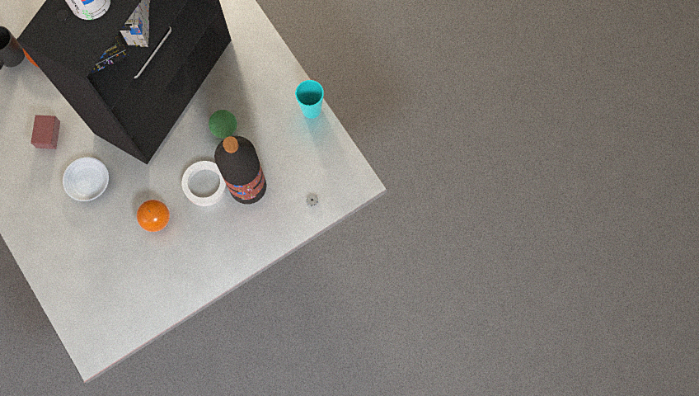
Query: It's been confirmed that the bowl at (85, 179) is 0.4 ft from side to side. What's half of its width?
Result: 0.2 ft
